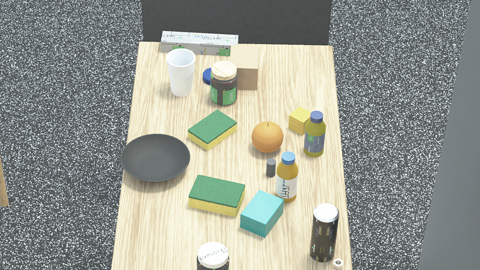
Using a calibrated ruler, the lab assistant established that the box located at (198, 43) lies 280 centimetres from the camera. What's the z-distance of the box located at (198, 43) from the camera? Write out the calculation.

Depth ≈ 280.0 cm (from the question)
No estimate is needed, so the answer is 280.0 cm.
